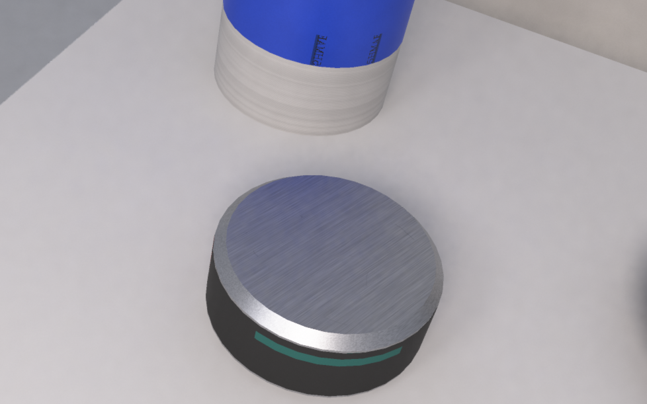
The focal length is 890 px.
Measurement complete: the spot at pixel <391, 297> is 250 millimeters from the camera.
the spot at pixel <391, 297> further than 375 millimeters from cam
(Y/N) N
